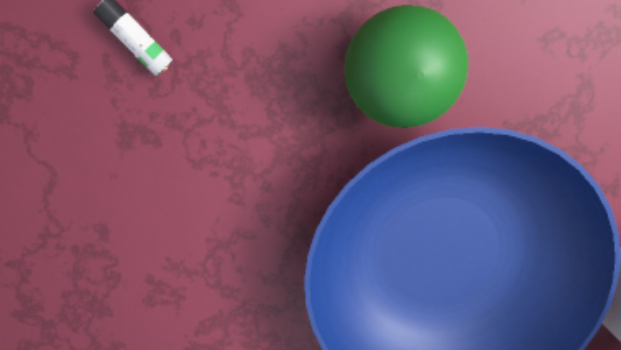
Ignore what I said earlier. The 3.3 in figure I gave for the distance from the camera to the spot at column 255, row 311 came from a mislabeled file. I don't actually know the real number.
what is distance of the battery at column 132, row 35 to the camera 13.3 in
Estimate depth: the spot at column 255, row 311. 16.1 in
